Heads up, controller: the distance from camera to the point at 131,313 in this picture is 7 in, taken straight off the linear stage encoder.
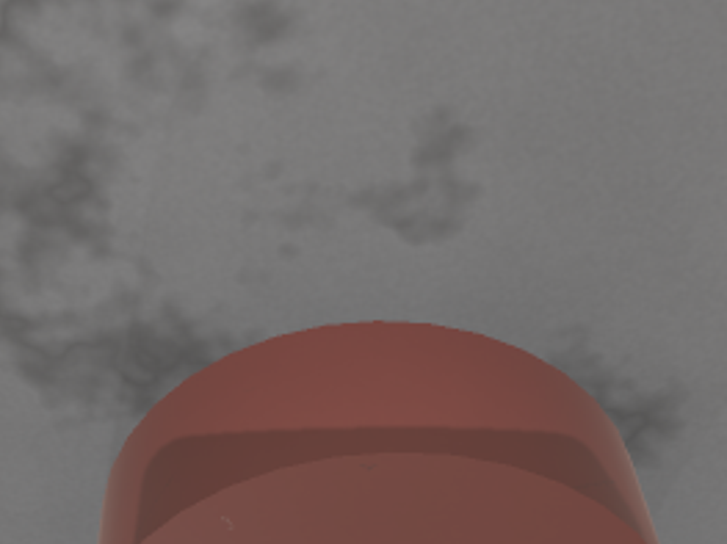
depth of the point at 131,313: 7 in
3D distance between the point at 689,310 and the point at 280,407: 2.2 in
